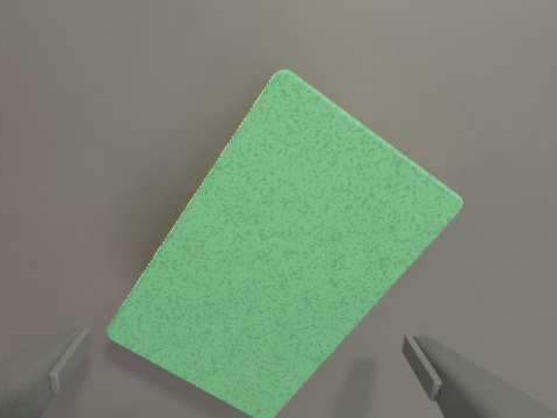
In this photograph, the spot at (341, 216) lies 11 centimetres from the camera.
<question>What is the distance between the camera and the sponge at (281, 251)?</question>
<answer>11.3 centimetres</answer>
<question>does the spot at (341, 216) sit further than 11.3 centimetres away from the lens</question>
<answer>no</answer>
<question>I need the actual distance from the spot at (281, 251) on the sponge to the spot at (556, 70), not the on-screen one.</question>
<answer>10.1 centimetres</answer>
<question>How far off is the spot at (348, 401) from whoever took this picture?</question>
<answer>16.1 centimetres</answer>
